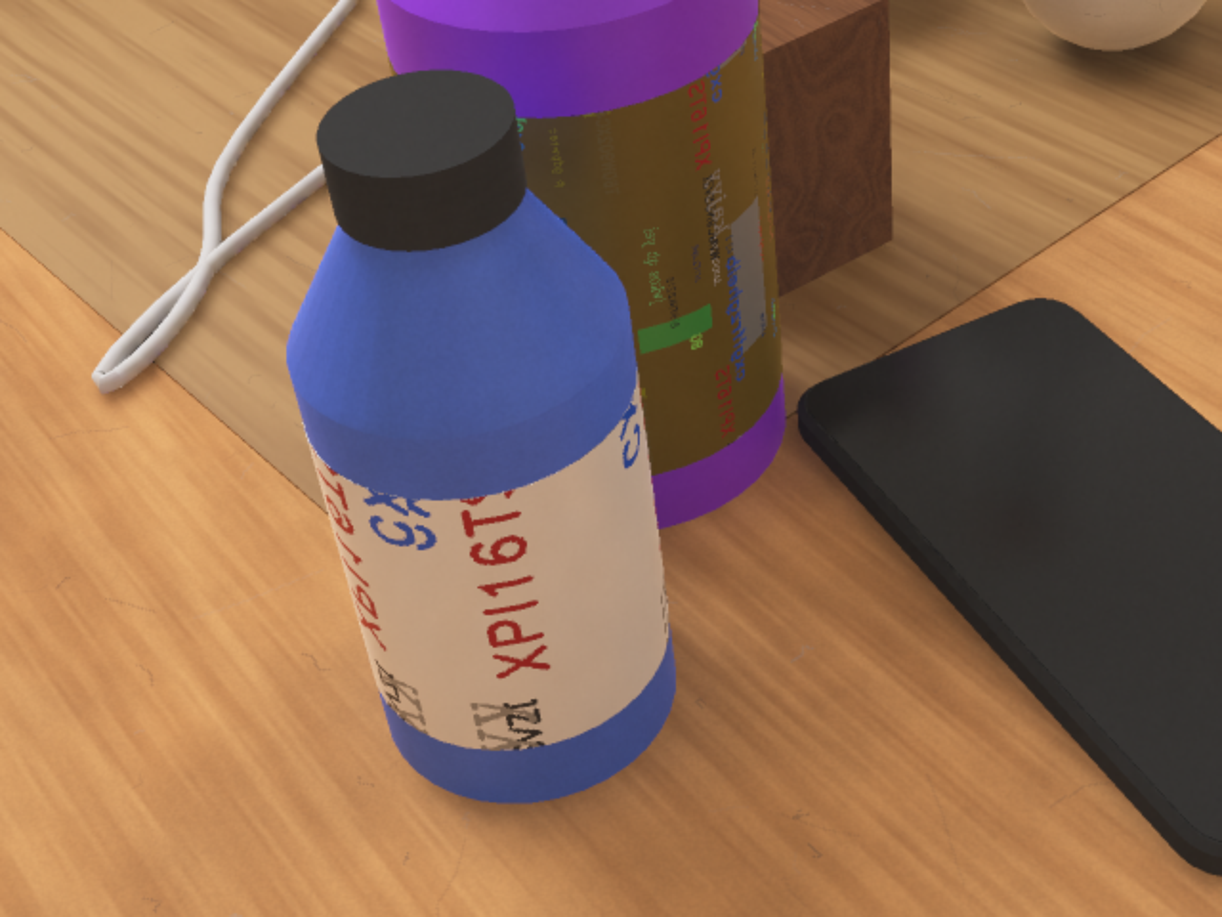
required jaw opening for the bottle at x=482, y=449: 0.054 m.
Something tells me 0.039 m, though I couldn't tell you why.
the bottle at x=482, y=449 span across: 0.054 m.
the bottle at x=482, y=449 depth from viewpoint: 0.294 m.
